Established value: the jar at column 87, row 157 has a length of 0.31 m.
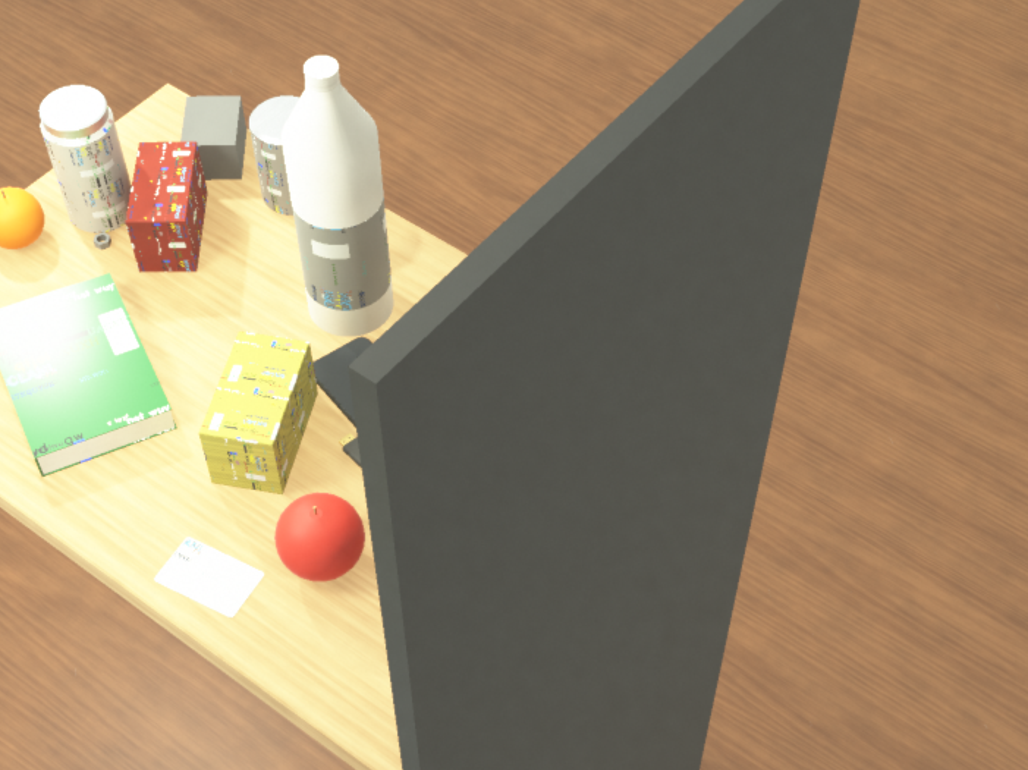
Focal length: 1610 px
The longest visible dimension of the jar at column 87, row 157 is 0.31 m.
